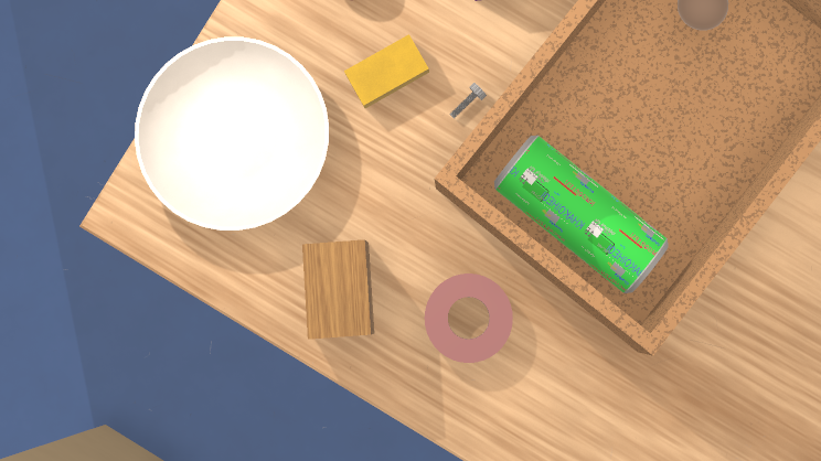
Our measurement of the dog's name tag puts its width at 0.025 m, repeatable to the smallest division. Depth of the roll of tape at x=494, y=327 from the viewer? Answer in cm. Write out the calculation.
True size ~ 6.7 cm
Opposite edges: (425, 318), (512, 318)
Size in pixels = 512 - 425 = 87 px
Focal length ~ 1920 px
Depth = focal length * true size / size in pixels = 1920 * 6.7 / 87 = 147.9 cm
